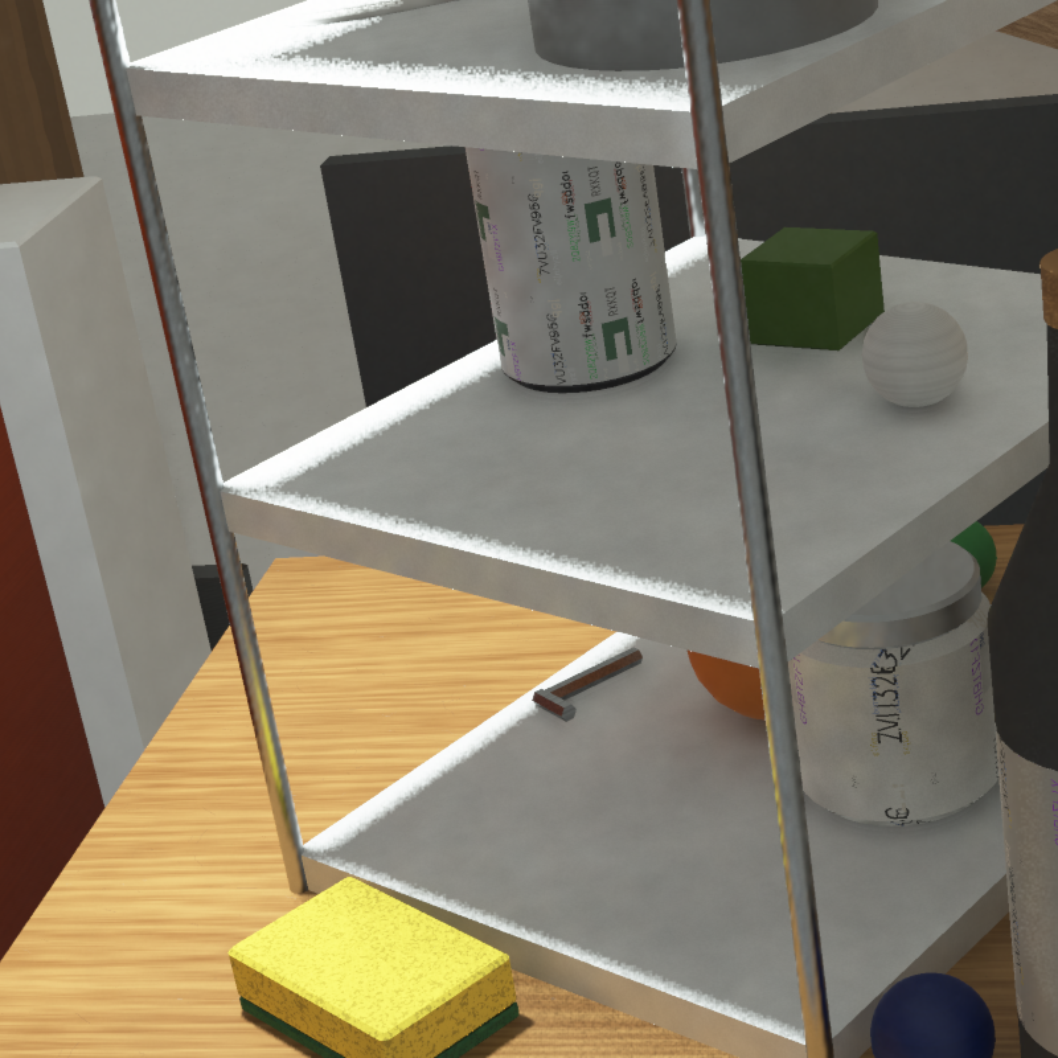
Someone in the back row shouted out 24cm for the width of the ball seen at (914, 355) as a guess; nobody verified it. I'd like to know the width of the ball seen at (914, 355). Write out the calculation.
Distance from the camera ~ 88.5 cm
Edge pixels: (862, 354), (967, 354)
Apparent span = 967 - 862 = 105 px
Focal length ~ 2370 px
True span = distance from the camera * apparent span / focal length = 88.5 * 105 / 2370 = 3.9 cm
